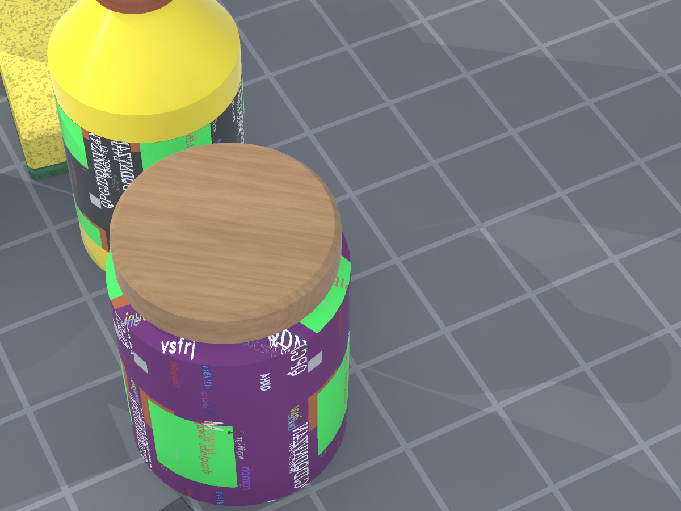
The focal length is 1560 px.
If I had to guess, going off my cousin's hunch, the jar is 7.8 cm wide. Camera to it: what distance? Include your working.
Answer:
True size ~ 7.3 cm
Endpoints: (117, 344), (349, 303)
Apparent size = sqrt((349 - 117)**2 + (344 - 303)**2) = 236 px
Distance = focal length * true size / apparent size = 1560 * 7.3 / 236 = 48.3 cm
